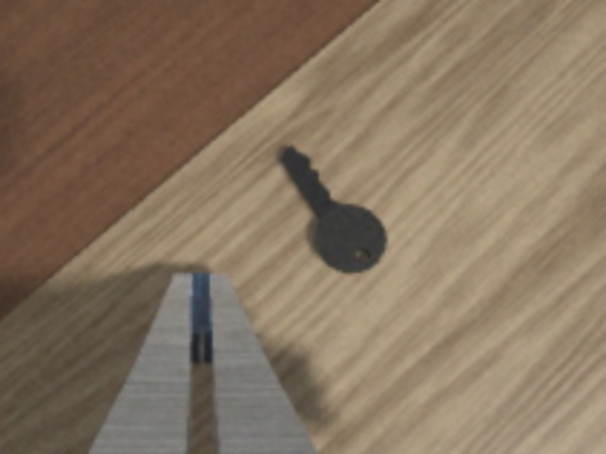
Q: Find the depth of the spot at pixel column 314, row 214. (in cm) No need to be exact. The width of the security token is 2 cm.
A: approx. 16 cm
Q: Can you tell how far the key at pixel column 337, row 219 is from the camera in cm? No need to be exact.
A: approx. 16 cm
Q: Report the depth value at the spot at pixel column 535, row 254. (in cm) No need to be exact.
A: approx. 16 cm
